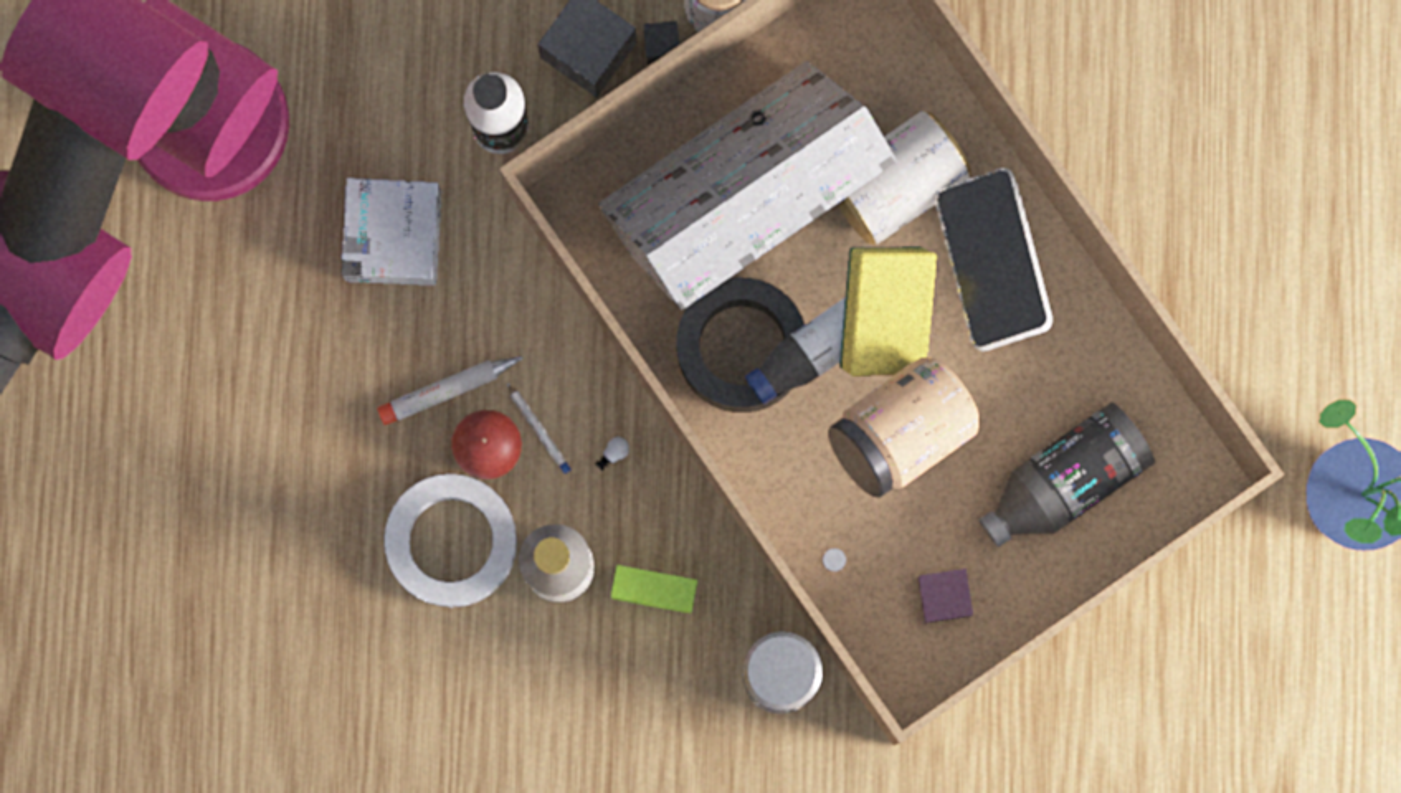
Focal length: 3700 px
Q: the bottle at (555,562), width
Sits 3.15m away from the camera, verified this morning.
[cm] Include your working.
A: Distance = 315.0 cm (your figure)
Edge pixels: (529, 534), (583, 589)
Size in the image = sqrt((583 - 529)**2 + (589 - 534)**2) = 77 px
Real size = distance * size in the image / focal length = 315.0 * 77 / 3700 = 6.6 cm
